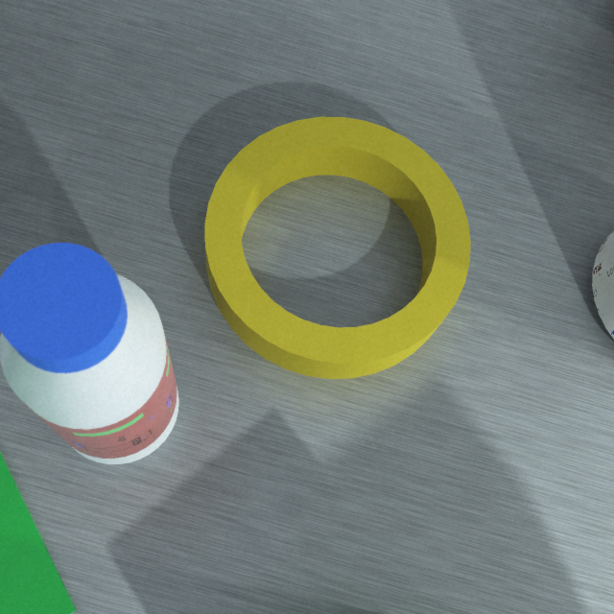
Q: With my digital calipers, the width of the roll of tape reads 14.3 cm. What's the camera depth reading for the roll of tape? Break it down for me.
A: Physical size ≈ 14.3 cm (given)
Edge pixels: (205, 247), (470, 247)
Size in the image = 470 - 205 = 265 px
Focal length ≈ 820 px
Distance = focal length * physical size / size in the image = 820 * 14.3 / 265 = 44.2 cm
